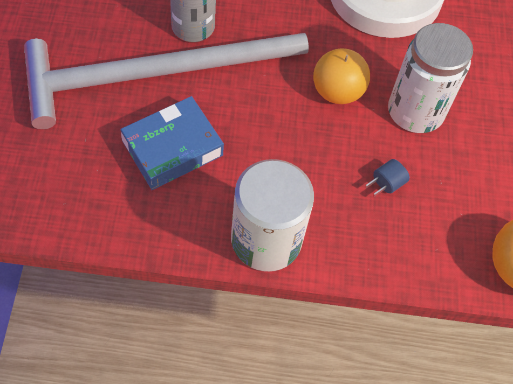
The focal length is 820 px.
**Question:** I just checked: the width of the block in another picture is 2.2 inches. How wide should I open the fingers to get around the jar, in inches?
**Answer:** Roughly 2.5 inches.

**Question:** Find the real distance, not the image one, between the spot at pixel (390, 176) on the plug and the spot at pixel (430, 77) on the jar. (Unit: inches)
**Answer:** Roughly 4.4 inches.

